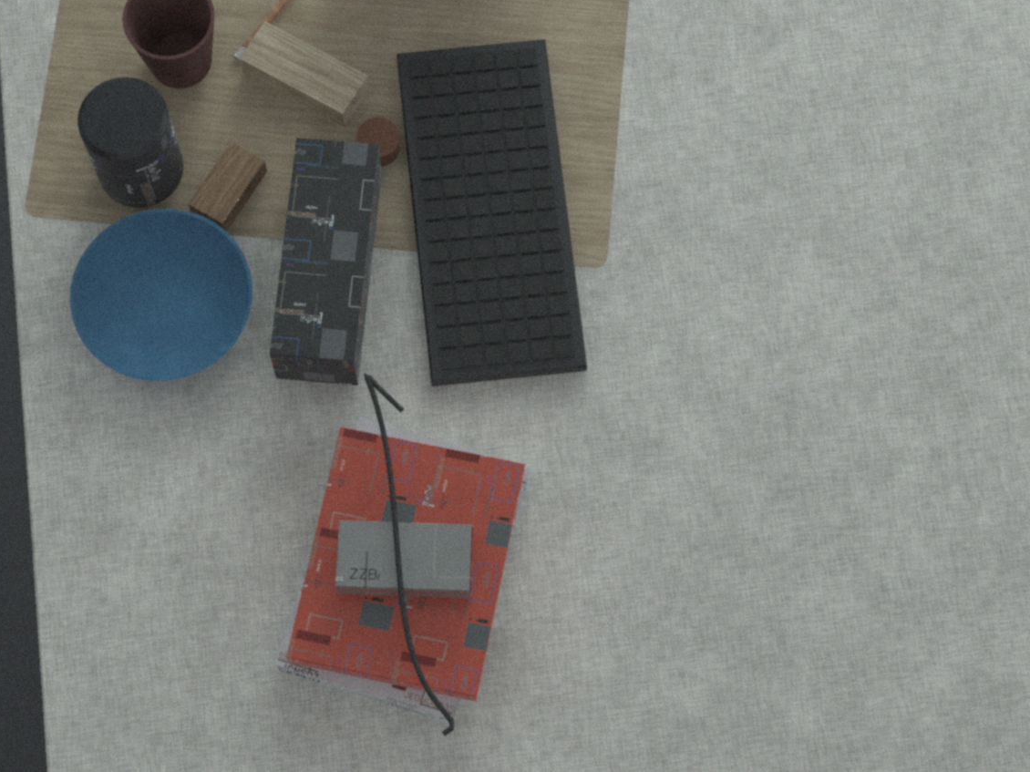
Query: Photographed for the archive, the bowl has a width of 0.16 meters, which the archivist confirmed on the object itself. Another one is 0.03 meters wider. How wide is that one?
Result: 0.19 meters
